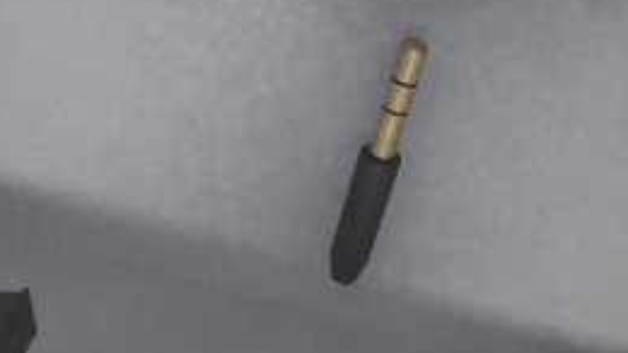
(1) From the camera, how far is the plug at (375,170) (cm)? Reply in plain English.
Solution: The camera sees the plug at (375,170) at a depth of 17.6 centimeters.
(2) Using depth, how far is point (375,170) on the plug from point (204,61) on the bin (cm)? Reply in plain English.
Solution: The direct distance between point (375,170) on the plug and point (204,61) on the bin works out to 4.8 centimeters.
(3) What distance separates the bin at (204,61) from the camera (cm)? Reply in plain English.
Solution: Measured from the camera, the bin at (204,61) is 17.6 centimeters away.
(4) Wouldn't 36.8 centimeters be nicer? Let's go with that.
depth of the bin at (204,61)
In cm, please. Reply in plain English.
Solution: The camera depth at the bin at (204,61) is 17.6 centimeters.
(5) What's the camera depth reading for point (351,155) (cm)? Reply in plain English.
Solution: Along the camera's viewing axis, point (351,155) is 18.6 centimeters out.
